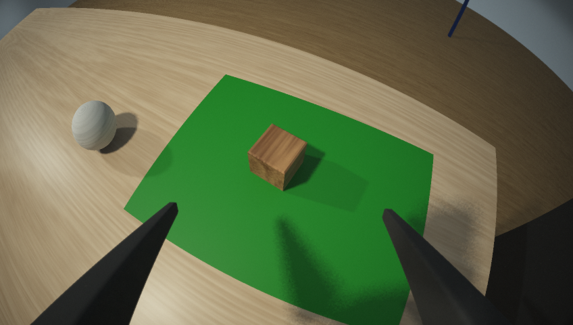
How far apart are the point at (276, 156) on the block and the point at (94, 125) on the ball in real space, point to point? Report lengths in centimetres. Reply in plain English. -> About 19.3 cm.
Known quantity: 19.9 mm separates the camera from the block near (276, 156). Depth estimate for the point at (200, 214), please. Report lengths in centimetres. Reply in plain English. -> Its depth is about 20.7 cm.
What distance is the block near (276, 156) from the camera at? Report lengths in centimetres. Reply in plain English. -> 19.9 mm can't be right. It looks like about 19.9 cm.
